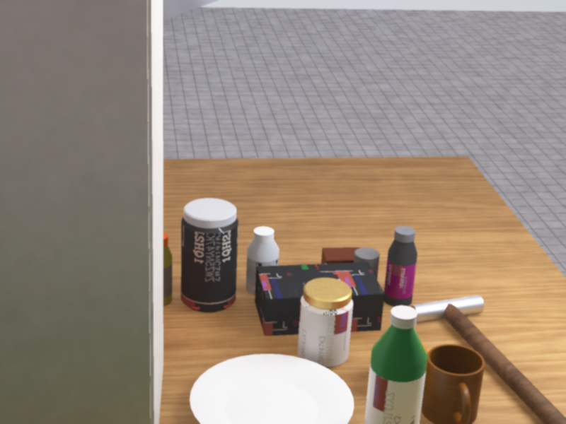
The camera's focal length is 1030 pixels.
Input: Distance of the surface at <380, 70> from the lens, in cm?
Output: Approx. 481.5 cm.
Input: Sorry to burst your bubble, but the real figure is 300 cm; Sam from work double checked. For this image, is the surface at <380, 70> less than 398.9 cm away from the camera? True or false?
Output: True.
